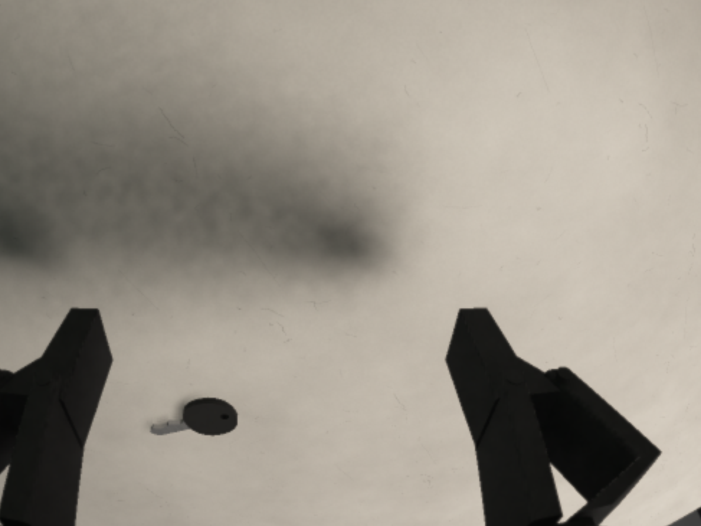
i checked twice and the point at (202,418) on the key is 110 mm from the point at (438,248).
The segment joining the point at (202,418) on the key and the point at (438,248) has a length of 110 mm.
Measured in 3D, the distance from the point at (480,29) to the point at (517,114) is 26 mm.
